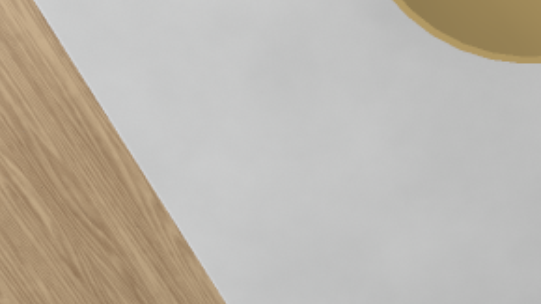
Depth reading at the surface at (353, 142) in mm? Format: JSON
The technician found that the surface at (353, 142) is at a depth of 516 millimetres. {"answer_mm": 516}
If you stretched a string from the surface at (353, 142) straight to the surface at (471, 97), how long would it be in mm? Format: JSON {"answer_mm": 78}
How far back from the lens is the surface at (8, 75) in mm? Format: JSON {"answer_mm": 1758}
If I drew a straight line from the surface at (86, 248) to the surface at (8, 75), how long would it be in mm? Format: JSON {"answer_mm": 433}
